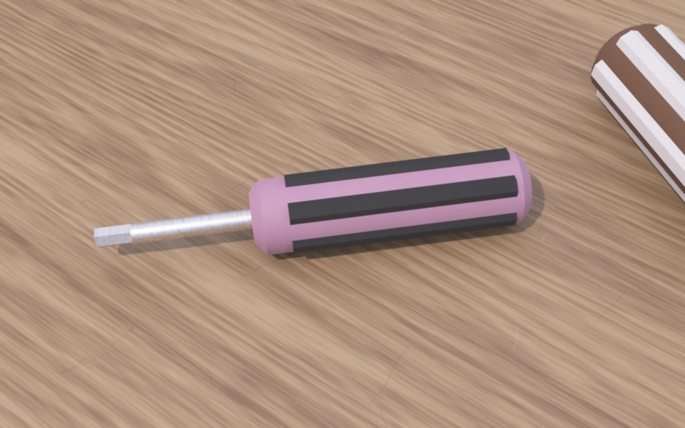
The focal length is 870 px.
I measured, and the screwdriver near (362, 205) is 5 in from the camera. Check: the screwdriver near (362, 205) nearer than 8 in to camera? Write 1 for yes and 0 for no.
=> 1
